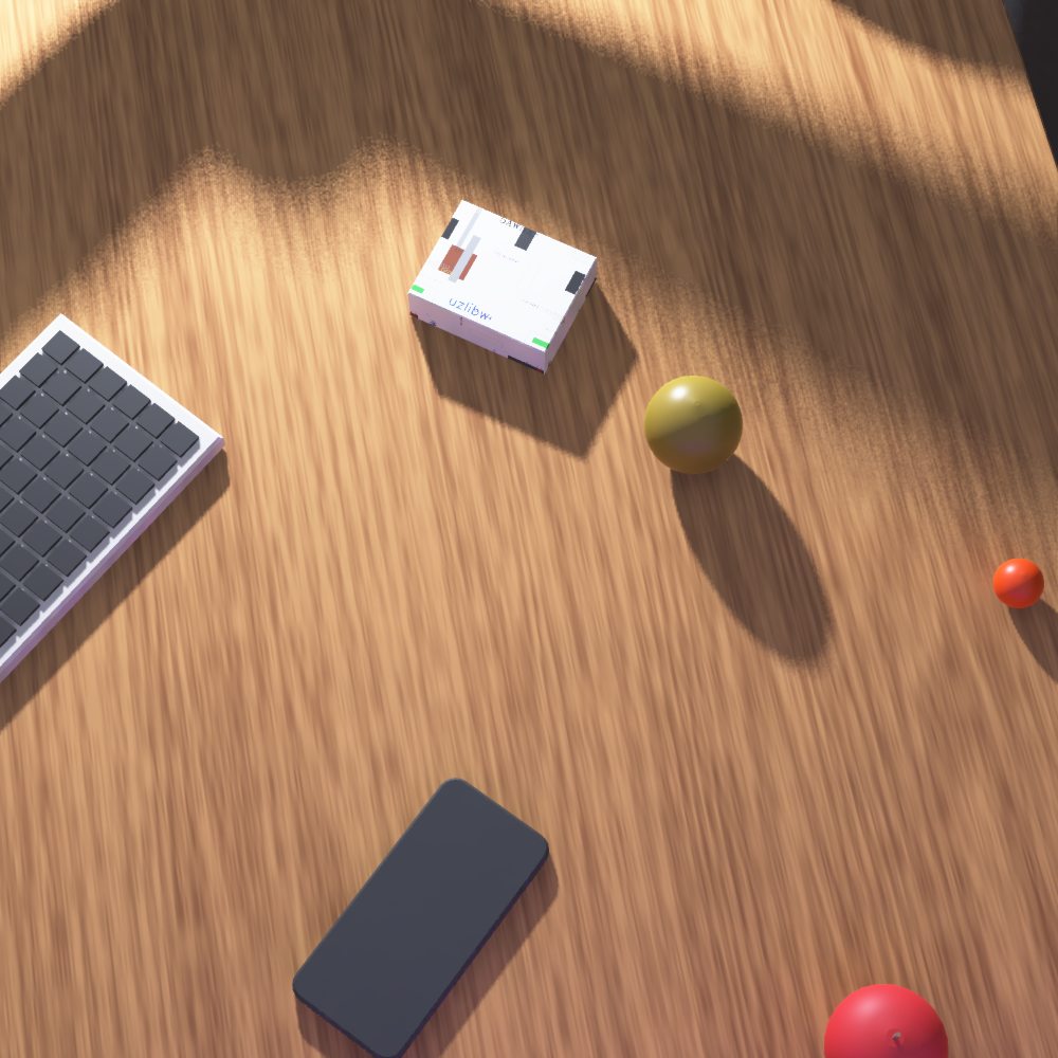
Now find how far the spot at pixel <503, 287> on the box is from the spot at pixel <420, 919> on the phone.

0.375 meters

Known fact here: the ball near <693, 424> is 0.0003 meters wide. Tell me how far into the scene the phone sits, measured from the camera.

1.143 meters

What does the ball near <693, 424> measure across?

About 0.055 meters, going by the photo. Is 0.0003 meters a typo?

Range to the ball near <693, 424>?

1.204 meters

